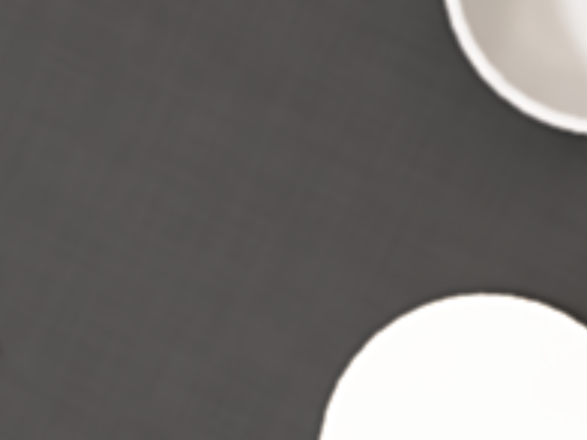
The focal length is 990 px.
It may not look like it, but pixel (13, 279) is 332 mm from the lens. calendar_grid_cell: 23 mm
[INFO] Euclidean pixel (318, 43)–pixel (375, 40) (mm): 18
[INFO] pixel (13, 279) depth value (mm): 332
